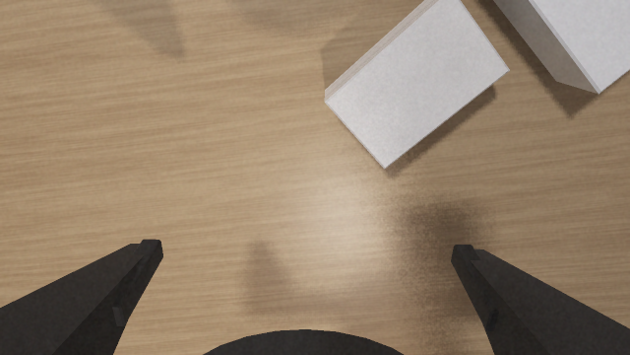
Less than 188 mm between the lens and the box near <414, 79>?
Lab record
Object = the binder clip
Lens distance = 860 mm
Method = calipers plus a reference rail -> yes
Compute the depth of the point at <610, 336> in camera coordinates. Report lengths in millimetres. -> 86 mm
